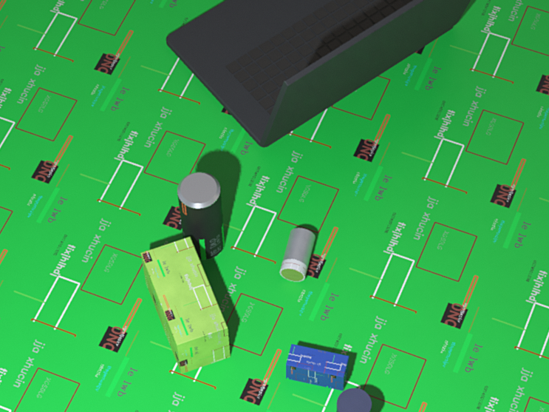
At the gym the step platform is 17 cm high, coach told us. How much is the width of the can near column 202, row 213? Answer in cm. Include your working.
Depth ≈ 201.1 cm
Endpoints: (180, 217), (222, 213)
Size in the image = sqrt((222 - 180)^2 + (217 - 213)^2) = 42 px
Focal length ≈ 1620 px
Physical size = depth * size in the image / focal length = 201.1 * 42 / 1620 = 5.2 cm
